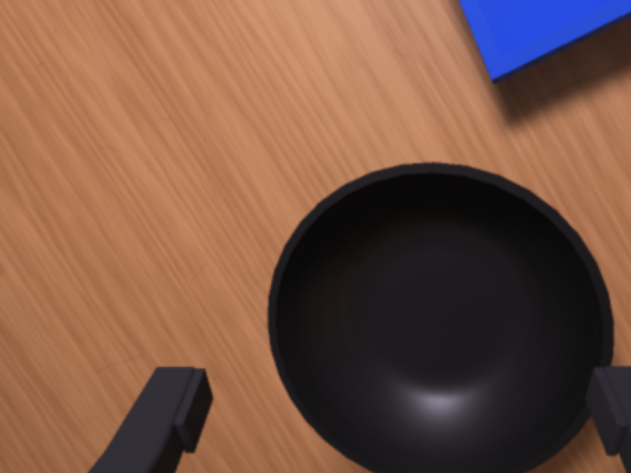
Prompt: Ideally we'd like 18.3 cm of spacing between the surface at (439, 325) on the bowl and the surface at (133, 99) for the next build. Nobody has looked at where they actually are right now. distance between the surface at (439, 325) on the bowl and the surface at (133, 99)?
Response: Measured in 3D, the distance from the surface at (439, 325) on the bowl to the surface at (133, 99) is 14.4 cm.

